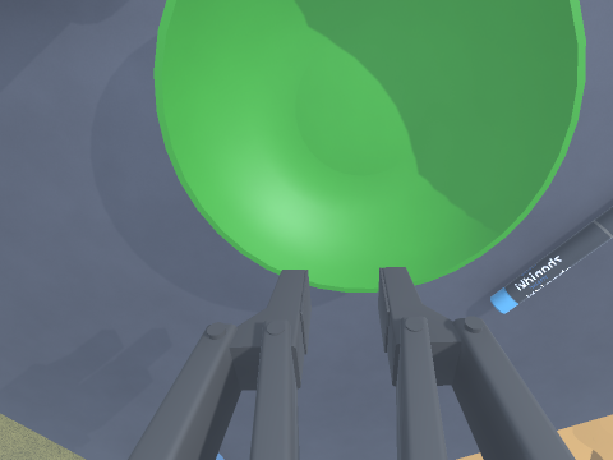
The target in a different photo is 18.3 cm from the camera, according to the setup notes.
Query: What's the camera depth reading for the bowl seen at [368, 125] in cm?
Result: 18.8 cm.
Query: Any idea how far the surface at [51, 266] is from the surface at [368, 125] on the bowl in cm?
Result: 23.7 cm.
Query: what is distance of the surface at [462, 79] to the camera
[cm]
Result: 16.8 cm.
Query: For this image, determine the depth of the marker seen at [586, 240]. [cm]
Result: 20.2 cm.
